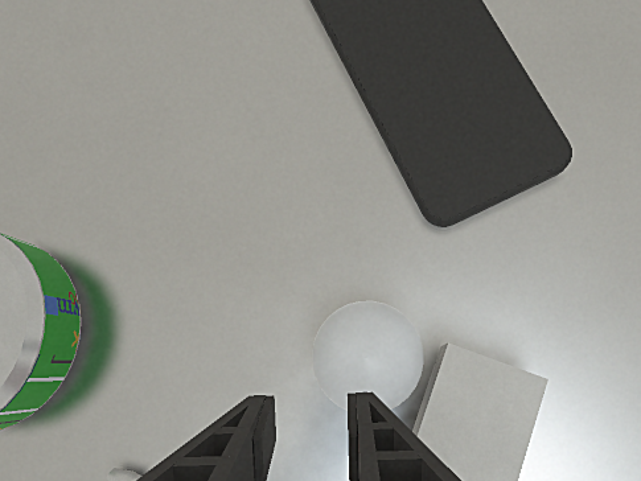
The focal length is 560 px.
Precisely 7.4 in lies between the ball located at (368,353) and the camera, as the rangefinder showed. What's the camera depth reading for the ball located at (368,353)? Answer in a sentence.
I'll go with the given 7.4 in.
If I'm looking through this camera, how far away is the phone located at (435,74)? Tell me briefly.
9.6 in from the camera.
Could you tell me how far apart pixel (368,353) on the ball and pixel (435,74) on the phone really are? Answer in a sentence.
It comes to 5.1 in.
